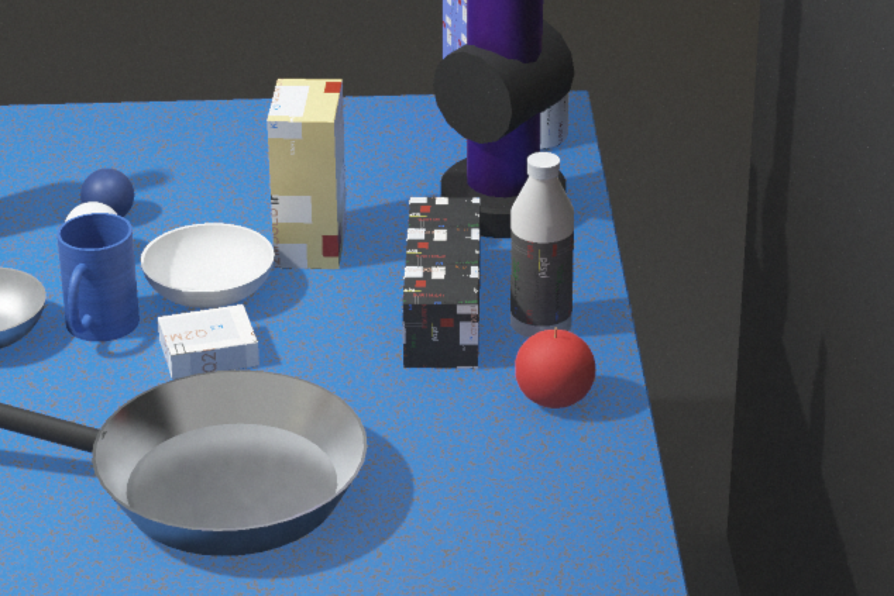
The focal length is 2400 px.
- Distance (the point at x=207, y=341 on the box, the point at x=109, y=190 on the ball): 0.29 metres
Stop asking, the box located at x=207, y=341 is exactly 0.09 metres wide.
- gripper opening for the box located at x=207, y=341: 0.09 metres
